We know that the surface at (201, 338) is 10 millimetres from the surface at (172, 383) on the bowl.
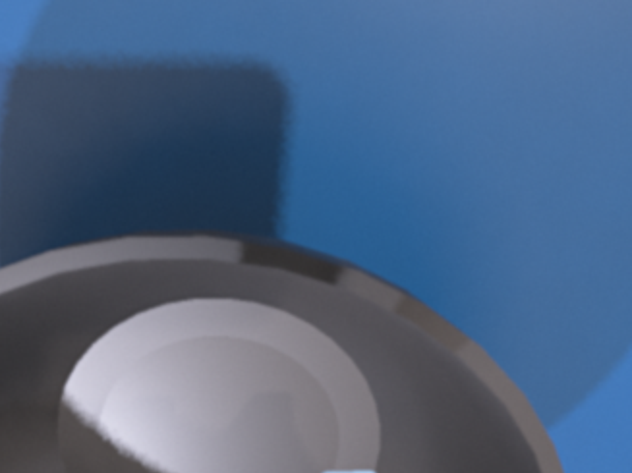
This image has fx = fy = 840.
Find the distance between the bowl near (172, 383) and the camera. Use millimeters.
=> ~143 millimetres
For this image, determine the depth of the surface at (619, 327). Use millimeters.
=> ~144 millimetres
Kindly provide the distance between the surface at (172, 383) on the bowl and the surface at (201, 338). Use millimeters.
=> 10 millimetres
